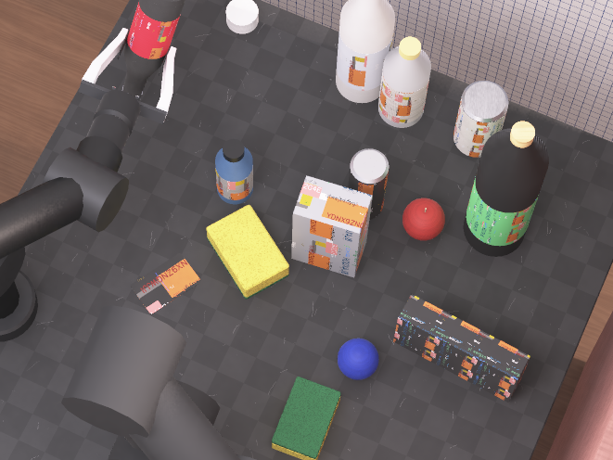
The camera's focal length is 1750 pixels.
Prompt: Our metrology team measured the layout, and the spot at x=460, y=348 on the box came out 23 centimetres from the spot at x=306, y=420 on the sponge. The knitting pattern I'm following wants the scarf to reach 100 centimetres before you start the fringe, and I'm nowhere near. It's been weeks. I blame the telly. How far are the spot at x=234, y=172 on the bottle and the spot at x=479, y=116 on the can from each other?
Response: 35 centimetres

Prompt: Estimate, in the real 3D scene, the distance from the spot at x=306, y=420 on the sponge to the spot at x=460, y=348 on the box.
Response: 23 centimetres

